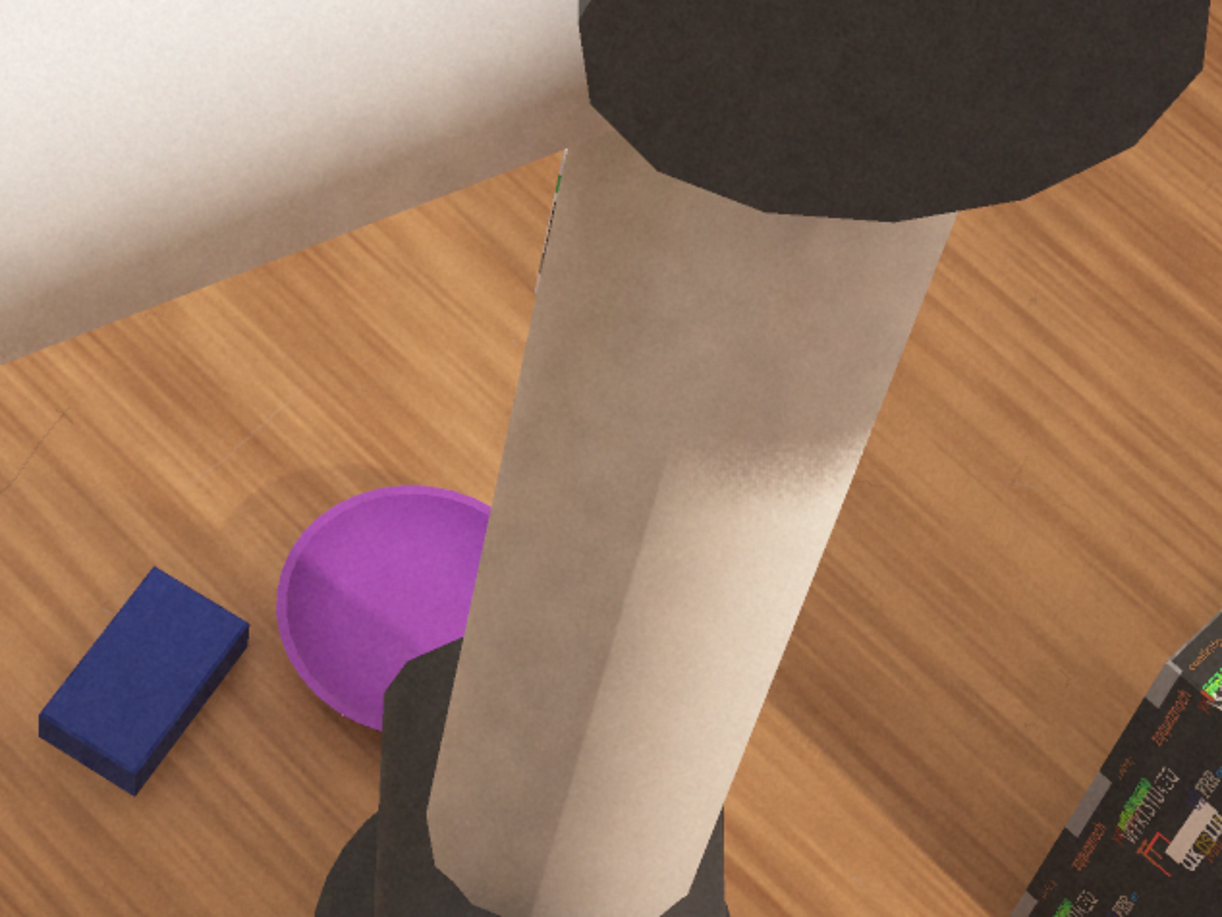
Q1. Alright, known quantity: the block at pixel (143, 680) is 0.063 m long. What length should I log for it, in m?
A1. 0.063 m

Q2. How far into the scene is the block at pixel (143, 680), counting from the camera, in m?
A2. 0.99 m

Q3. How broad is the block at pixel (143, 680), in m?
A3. 0.037 m

